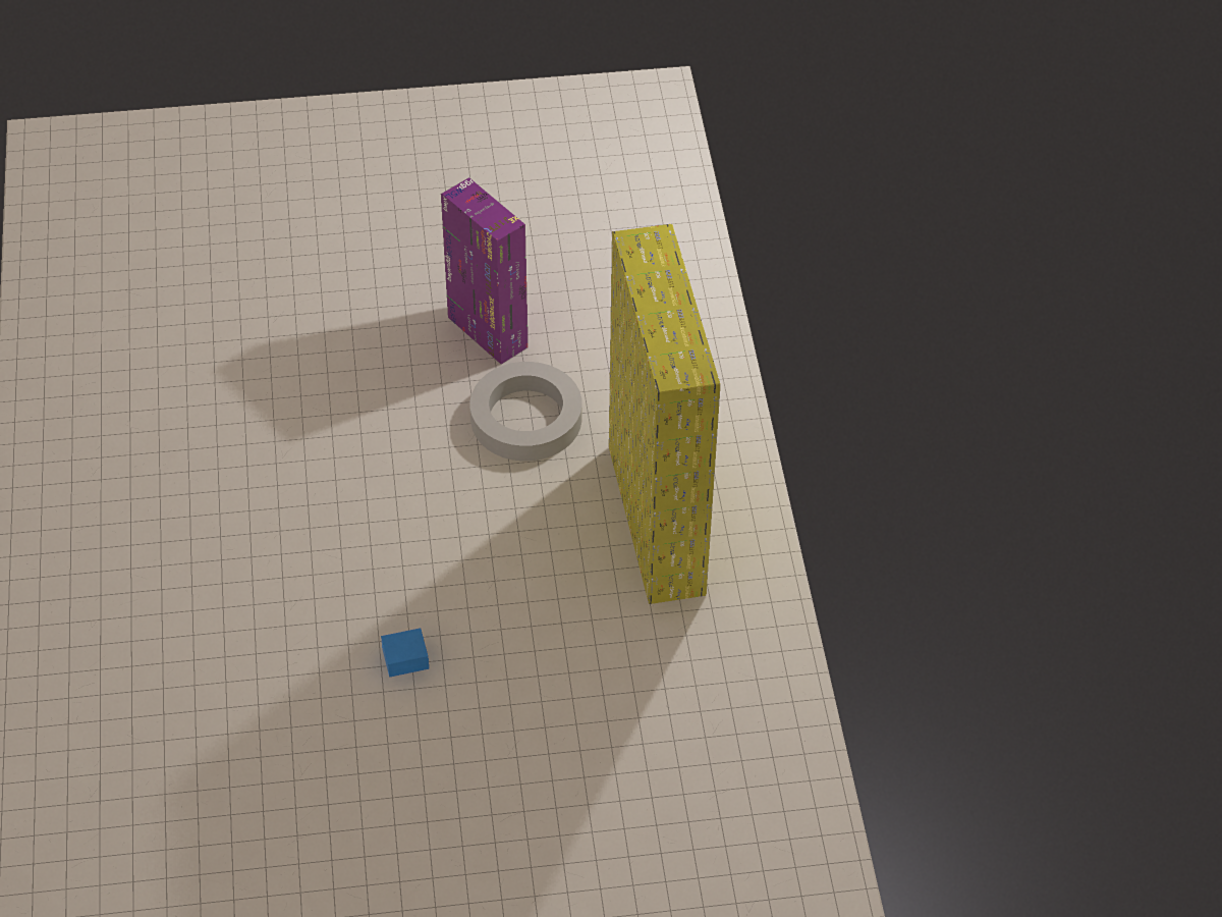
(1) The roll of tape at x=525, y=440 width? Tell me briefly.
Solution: The true width of the roll of tape at x=525, y=440 is 11cm.
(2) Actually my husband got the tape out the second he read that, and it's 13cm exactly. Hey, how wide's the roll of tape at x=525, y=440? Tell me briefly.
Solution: Measured across, the roll of tape at x=525, y=440 comes to 13cm.
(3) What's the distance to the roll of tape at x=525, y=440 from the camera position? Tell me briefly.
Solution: The range from the camera to the roll of tape at x=525, y=440 is 283cm.
